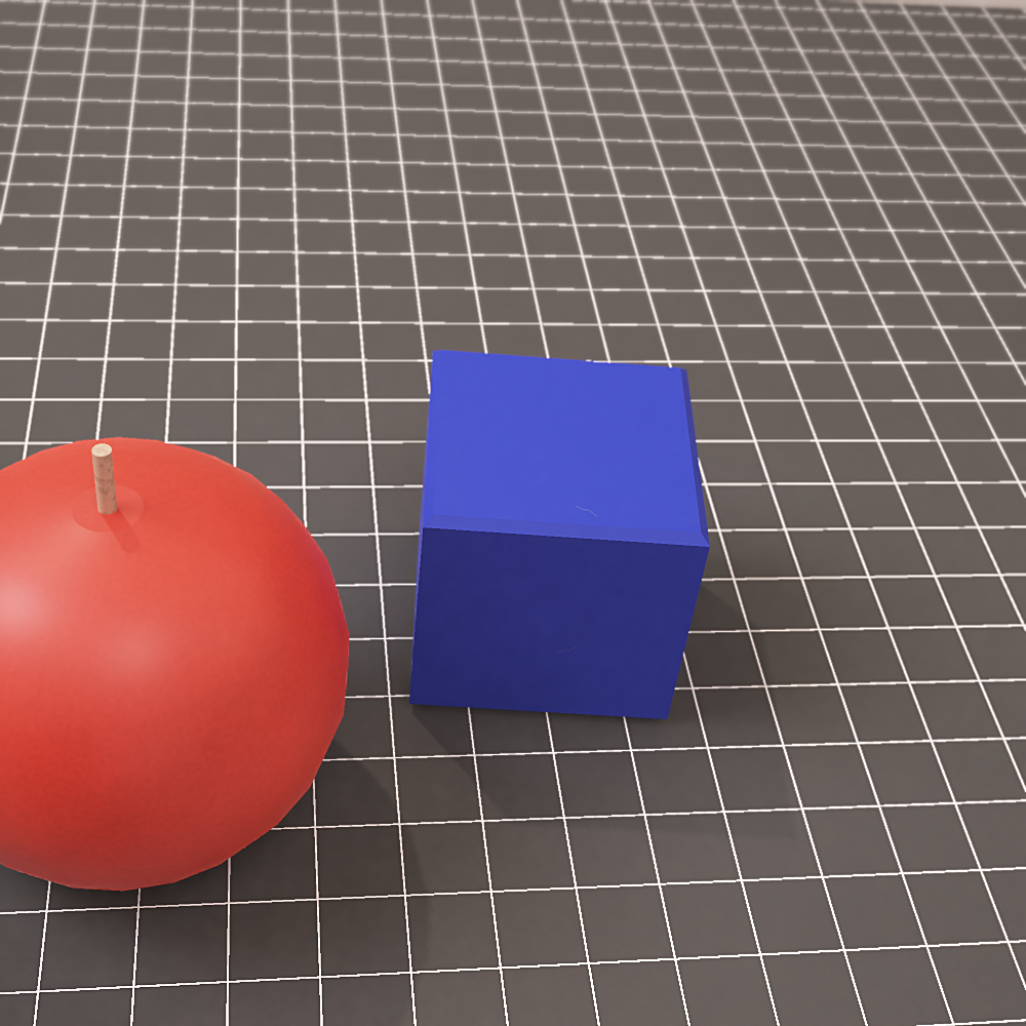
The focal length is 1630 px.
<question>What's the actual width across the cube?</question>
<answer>about 4.4 cm</answer>
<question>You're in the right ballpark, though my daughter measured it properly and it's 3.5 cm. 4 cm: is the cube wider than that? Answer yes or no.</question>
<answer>no</answer>
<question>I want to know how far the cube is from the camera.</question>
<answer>about 19.6 cm</answer>
